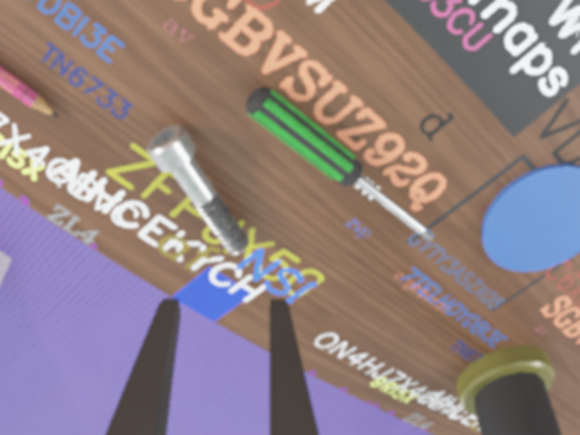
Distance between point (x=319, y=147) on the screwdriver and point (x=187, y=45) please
91 mm
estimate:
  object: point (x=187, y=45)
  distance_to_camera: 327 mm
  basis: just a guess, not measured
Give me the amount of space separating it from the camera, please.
299 mm
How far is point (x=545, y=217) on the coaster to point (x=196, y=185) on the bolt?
234 mm
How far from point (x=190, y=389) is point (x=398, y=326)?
1567 mm
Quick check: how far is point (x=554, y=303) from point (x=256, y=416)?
1708 mm
